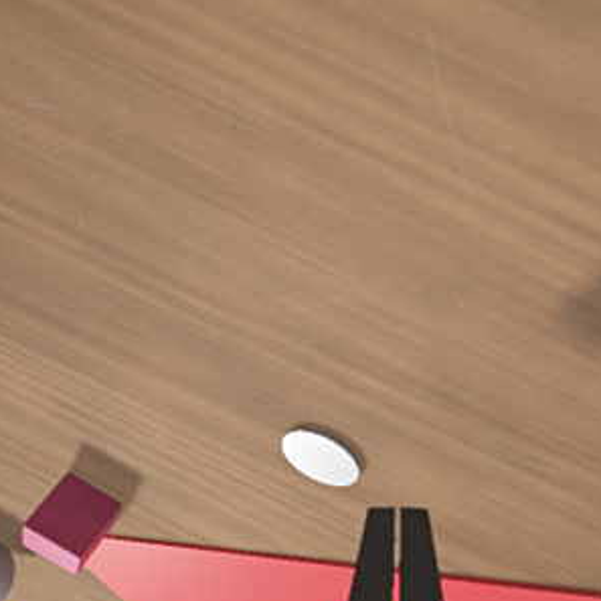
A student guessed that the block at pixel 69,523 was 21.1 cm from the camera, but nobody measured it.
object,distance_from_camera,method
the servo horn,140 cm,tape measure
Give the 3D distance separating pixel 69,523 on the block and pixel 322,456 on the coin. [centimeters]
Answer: roughly 12.7 cm
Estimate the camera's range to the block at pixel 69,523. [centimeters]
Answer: roughly 25.4 cm
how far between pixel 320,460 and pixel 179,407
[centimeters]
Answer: roughly 4.4 cm
